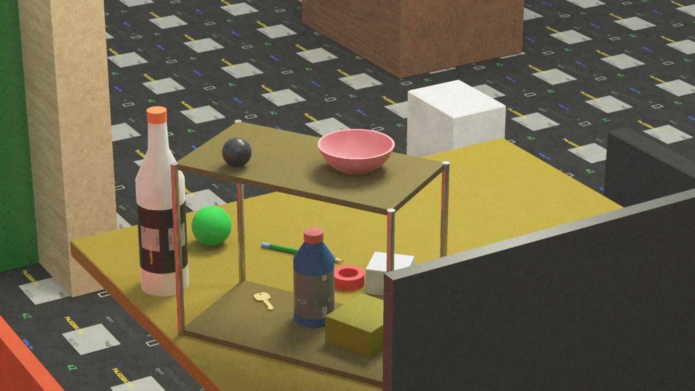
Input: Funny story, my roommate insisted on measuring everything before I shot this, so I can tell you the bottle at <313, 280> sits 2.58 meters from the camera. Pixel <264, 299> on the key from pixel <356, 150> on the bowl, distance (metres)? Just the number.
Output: 0.32
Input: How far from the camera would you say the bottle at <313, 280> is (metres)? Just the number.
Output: 2.58
